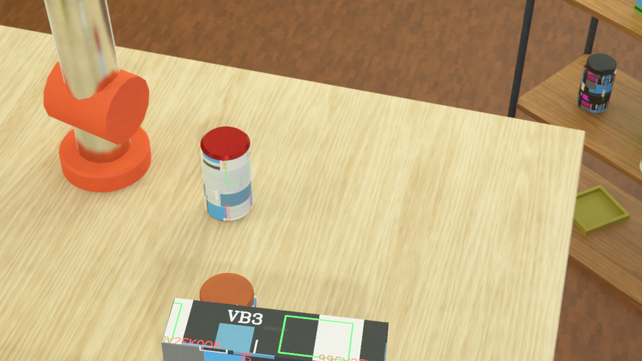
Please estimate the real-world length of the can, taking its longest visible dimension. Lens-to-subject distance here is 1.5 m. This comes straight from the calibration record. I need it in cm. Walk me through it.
Distance from the camera = 150.0 cm, as given
Endpoints: (224, 126), (228, 220)
Span in the image = √((228 − 224)² + (220 − 126)²) = 94 px
Focal length ≈ 1100 px
Physical span = distance from the camera × span in the image ÷ focal length = 150.0 × 94 ÷ 1100 = 12.8 cm
